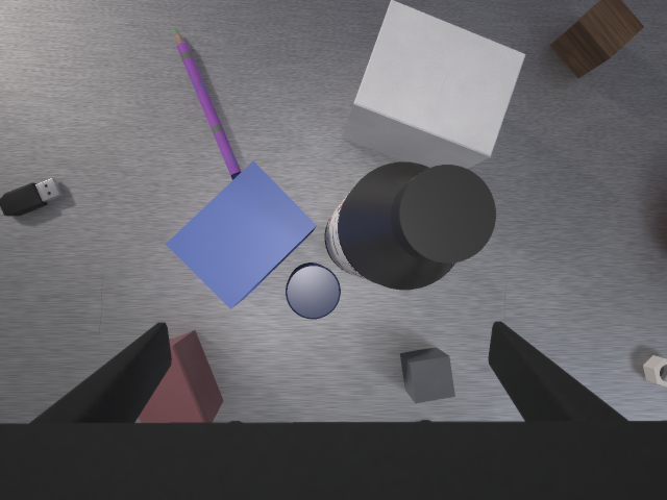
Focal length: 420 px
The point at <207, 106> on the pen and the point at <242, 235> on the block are 108 millimetres apart.
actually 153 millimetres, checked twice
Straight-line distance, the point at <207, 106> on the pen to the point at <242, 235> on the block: 153 millimetres.
